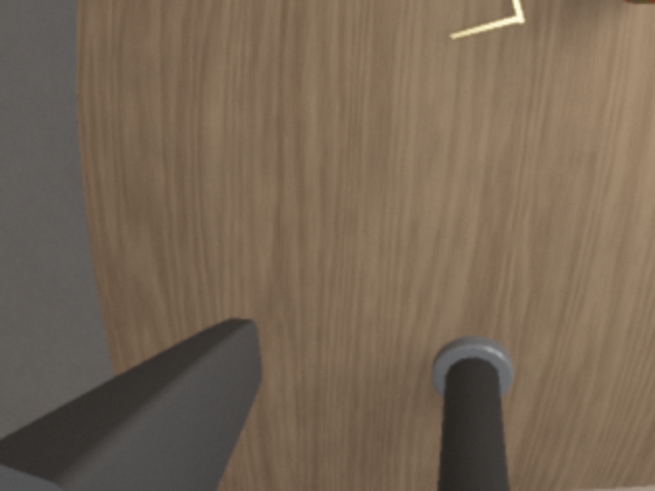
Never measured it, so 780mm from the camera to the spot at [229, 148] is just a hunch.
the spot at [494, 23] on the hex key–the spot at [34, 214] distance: 1669mm
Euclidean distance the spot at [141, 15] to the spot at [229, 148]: 169mm
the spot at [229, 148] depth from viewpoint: 560mm
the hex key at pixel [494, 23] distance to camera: 443mm
